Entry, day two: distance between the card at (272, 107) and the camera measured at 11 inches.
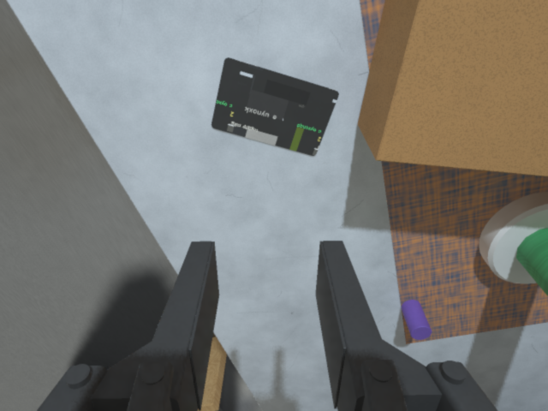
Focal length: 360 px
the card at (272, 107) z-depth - 11 inches
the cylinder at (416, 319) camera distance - 14.4 inches
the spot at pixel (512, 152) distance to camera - 8.8 inches
